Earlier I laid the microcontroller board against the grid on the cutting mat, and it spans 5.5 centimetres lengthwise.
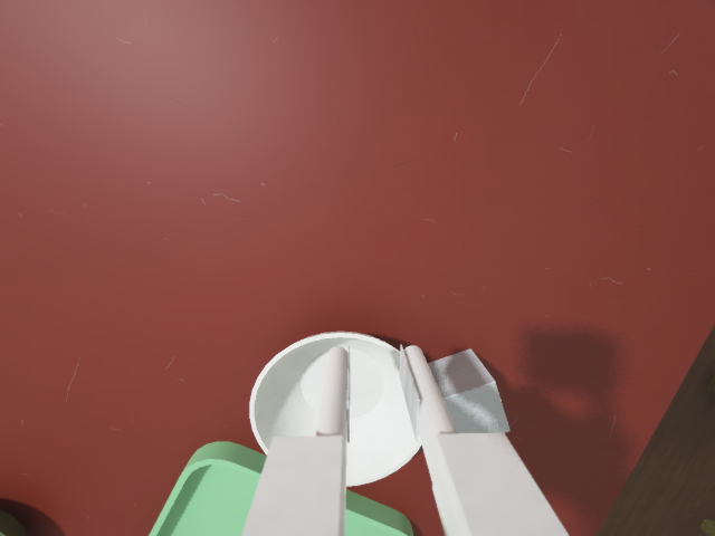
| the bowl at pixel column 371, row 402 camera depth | 22.9 centimetres |
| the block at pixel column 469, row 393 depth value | 18.6 centimetres |
